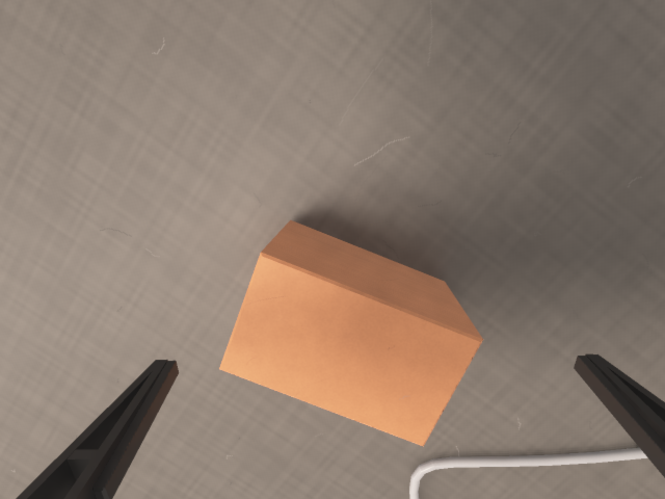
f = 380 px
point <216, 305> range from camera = 7 inches.
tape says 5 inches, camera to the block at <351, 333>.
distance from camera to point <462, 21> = 6 inches.
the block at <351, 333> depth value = 5 inches.
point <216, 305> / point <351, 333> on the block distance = 4 inches.
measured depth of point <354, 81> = 6 inches.
